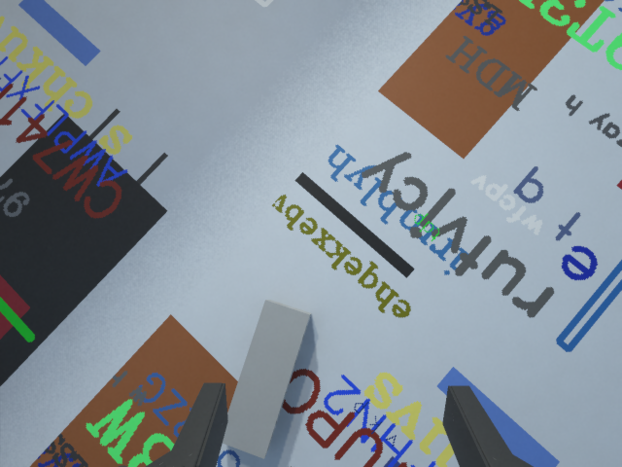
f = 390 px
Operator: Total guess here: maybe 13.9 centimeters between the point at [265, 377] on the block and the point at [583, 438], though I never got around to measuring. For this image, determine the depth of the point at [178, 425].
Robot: Approx. 23.1 centimeters.
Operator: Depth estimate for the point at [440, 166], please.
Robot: Approx. 24.5 centimeters.
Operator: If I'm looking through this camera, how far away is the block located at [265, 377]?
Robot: Approx. 21.7 centimeters.
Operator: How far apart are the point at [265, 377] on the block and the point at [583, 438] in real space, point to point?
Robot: Approx. 18 centimeters.
